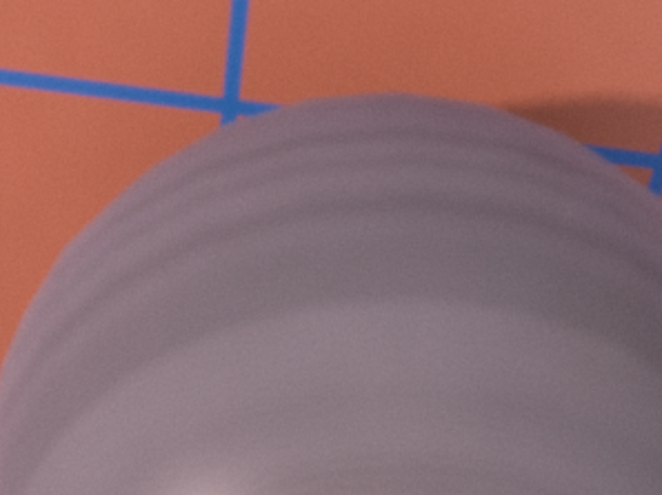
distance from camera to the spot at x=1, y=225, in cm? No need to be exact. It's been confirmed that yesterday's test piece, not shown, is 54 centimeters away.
10 centimeters
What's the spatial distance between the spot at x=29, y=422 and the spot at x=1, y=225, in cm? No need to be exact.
4 centimeters
